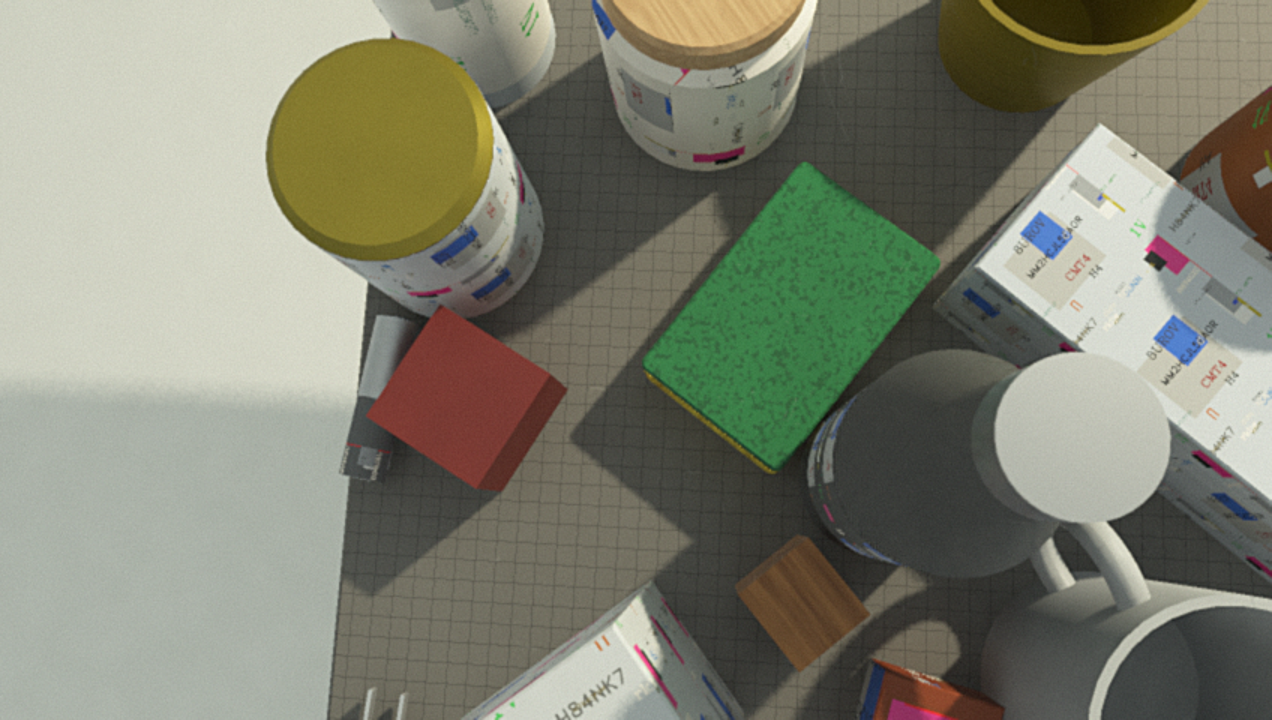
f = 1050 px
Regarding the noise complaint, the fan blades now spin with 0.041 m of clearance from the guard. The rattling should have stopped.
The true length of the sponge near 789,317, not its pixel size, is 0.102 m.
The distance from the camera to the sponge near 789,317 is 0.391 m.
